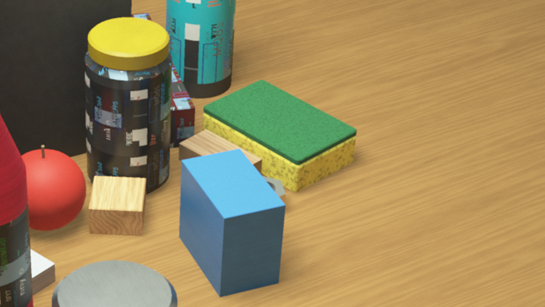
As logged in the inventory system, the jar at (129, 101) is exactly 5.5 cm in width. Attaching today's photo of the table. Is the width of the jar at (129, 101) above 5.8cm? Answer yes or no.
No

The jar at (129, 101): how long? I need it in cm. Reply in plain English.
10.3cm end to end.

